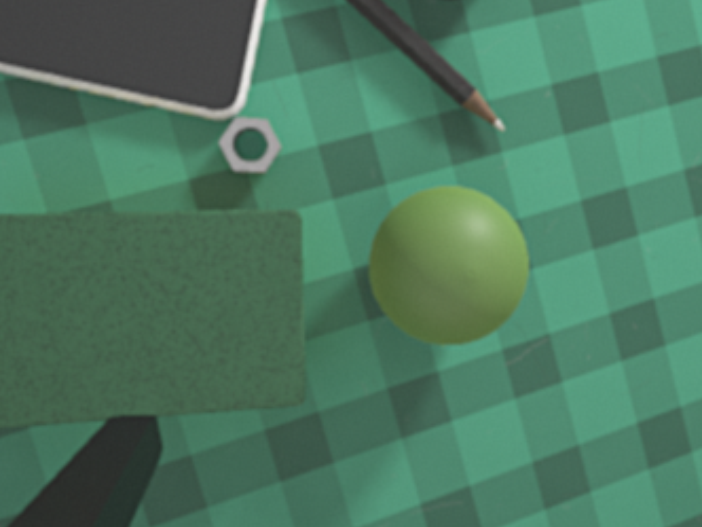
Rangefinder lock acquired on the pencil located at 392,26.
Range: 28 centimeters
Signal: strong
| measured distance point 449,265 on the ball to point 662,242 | 16 centimeters |
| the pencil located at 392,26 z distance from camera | 28 centimeters |
